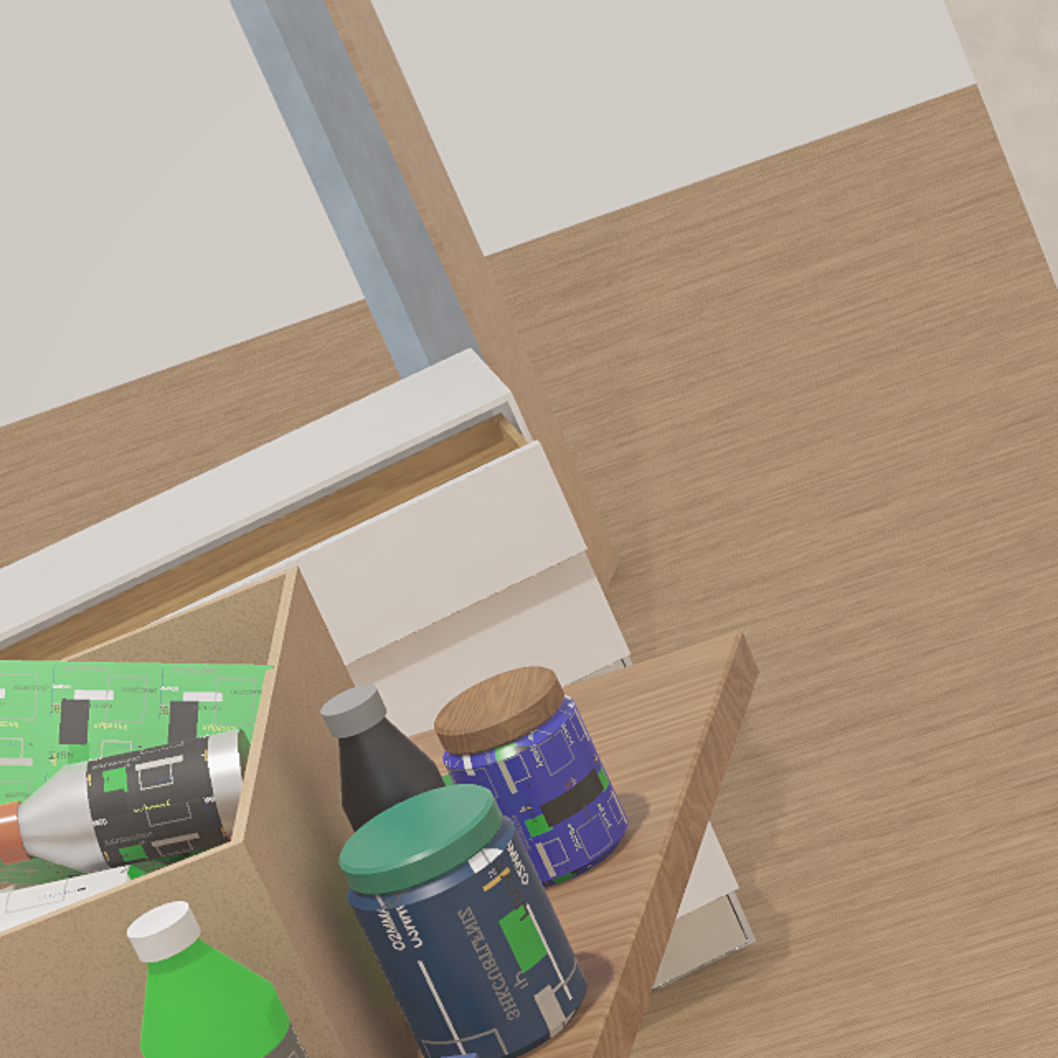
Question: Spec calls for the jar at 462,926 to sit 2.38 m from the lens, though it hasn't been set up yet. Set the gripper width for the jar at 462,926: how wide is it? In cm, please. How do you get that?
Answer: Depth ≈ 207.7 cm
Edge pixels: (382, 966), (544, 888)
Apparent size = √((544 - 382)² + (966 - 888)²) = 180 px
Focal length ≈ 4360 px
True size = depth × apparent size / focal length = 207.7 × 180 / 4360 = 8.6 cm
